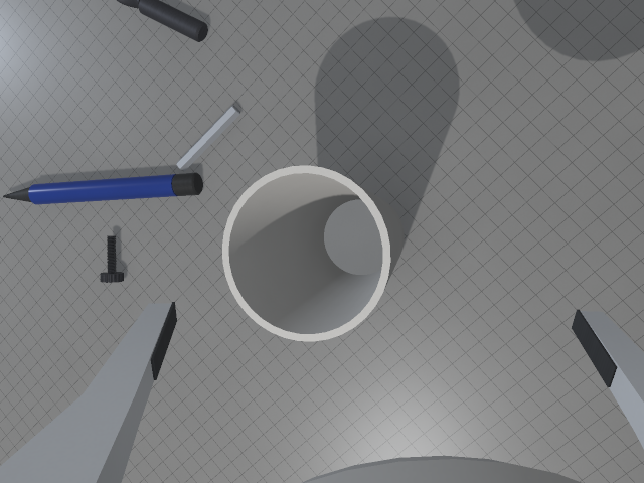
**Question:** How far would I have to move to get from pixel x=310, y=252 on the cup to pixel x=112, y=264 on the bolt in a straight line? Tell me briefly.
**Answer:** Around 140 mm.

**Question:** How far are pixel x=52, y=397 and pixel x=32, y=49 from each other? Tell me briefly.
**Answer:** Estimated: 236 mm.

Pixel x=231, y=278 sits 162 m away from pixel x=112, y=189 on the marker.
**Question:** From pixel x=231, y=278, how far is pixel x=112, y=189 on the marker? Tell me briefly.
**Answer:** It looks closer to 162 mm, so I'd double-check that 162 m.

